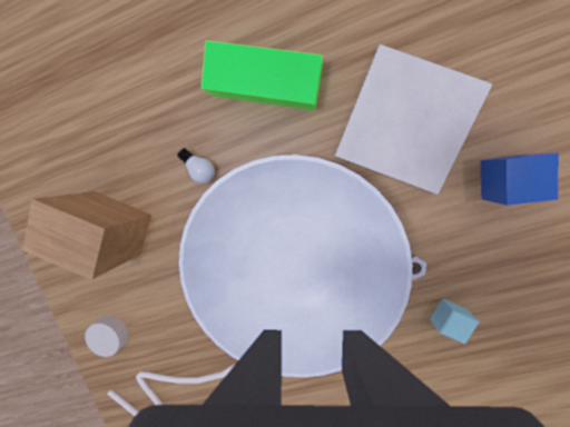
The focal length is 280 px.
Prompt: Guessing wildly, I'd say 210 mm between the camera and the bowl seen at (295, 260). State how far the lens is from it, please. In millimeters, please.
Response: about 278 mm

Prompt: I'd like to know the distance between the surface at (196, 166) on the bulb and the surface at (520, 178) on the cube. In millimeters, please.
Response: about 262 mm

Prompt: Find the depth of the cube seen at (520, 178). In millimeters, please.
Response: about 212 mm

